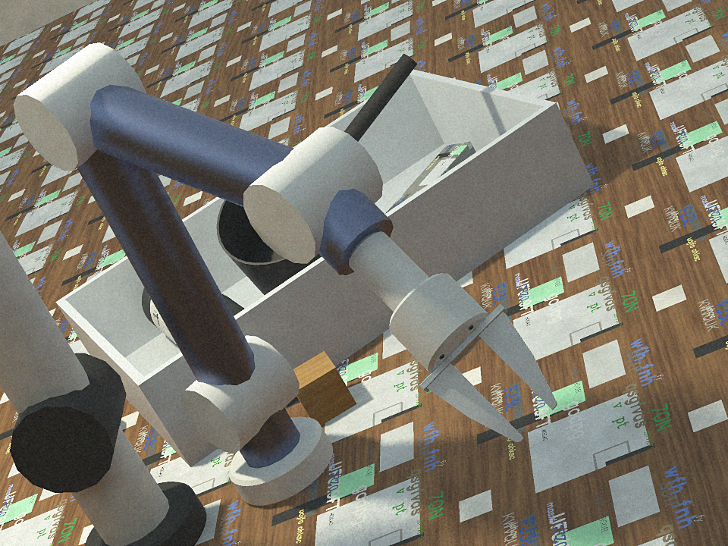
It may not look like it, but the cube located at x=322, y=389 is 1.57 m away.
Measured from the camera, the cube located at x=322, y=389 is 1.57 m away.
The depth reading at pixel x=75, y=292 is 1.92 m.
